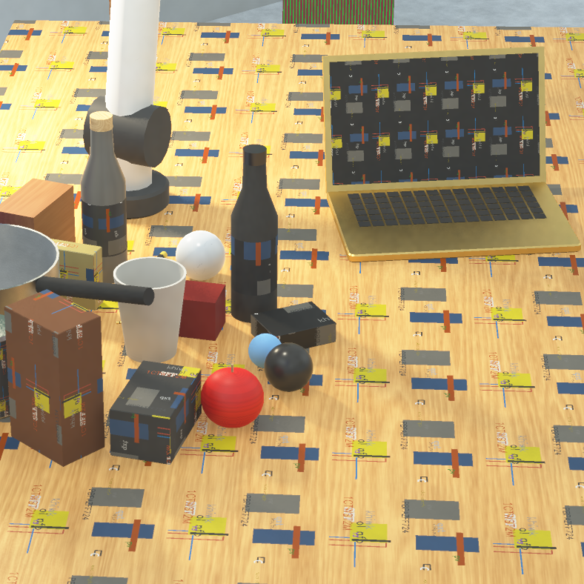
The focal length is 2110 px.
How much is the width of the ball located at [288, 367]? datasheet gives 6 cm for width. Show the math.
Real size = 6.0 cm, as given
There's nothing to calculate: the width is 6.0 cm.
